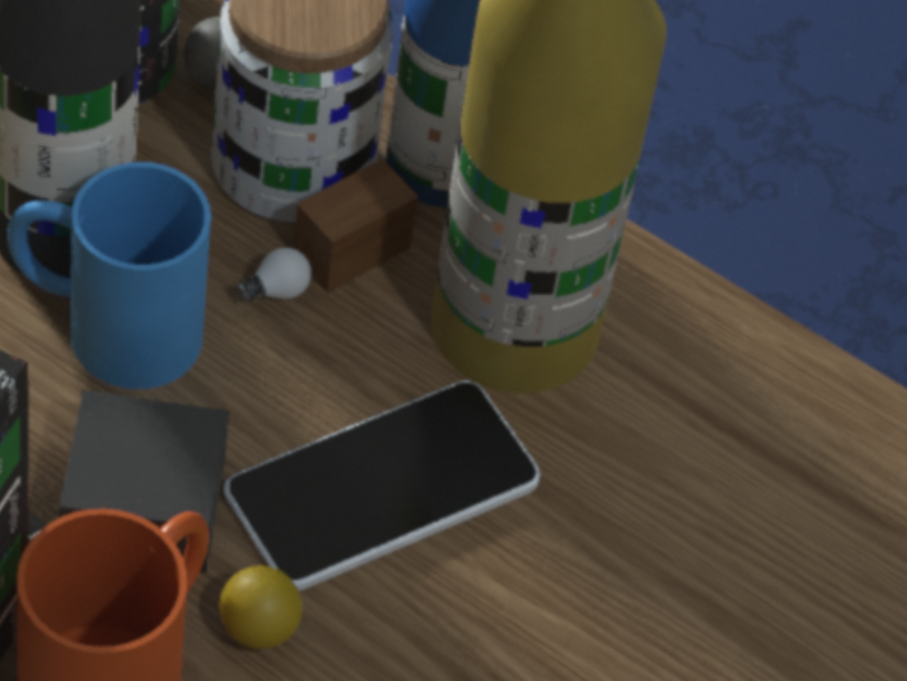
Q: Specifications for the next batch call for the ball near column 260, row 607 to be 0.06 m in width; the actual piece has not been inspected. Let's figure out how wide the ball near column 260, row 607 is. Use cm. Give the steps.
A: Depth ≈ 154.9 cm
Edges: (231, 578), (288, 635)
Size in pixels = √((288 - 231)² + (635 - 578)²) = 81 px
Focal length ≈ 3250 px
Physical size = depth × size in pixels / focal length = 154.9 × 81 / 3250 = 3.9 cm
